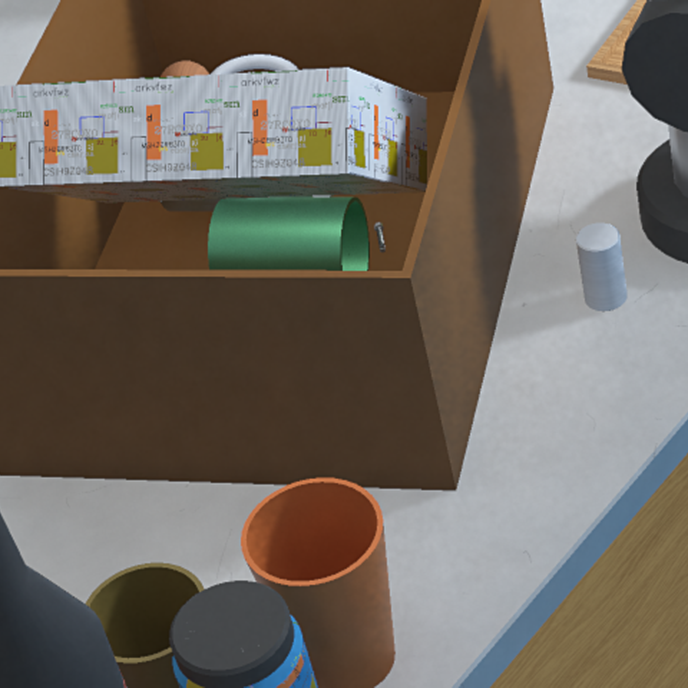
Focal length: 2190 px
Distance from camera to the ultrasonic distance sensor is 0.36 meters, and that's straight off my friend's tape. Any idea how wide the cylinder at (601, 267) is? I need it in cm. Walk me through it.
Depth ≈ 138.1 cm
Edge pixels: (581, 269), (622, 264)
Span in the image = √((622 - 581)² + (269 - 264)²) = 41 px
Actual span = depth · span in the image / focal length = 138.1 · 41 / 2190 = 2.6 cm
